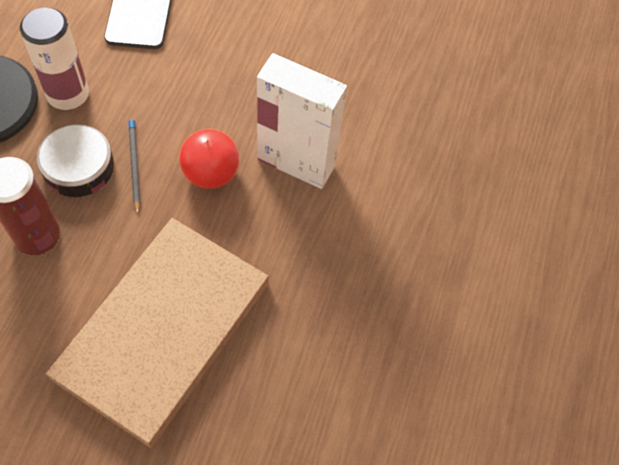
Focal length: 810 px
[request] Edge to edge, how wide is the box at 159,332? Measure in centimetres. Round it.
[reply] ~14 centimeters
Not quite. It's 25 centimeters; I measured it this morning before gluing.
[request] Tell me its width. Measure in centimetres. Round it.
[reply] 25 centimeters
